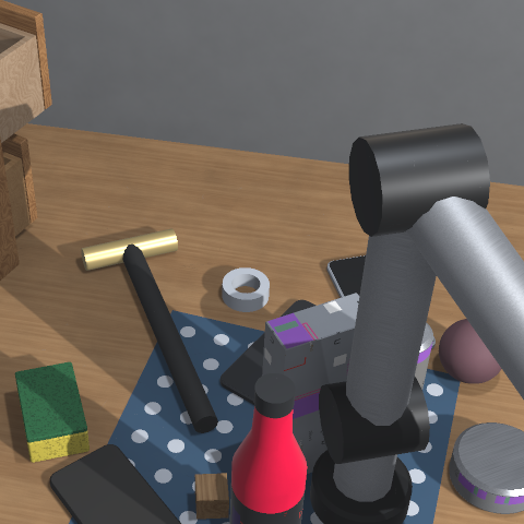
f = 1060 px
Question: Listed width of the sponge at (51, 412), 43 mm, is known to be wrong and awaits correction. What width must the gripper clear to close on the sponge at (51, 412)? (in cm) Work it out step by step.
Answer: Depth: about 103.3 cm
Endpoints: (23, 417), (82, 406)
Span in the image = sqrt((82 - 23)^2 + (417 - 406)^2) = 60 px
Real span = depth * span in the image / focal length = 103.3 * 60 / 1060 = 5.8 cm
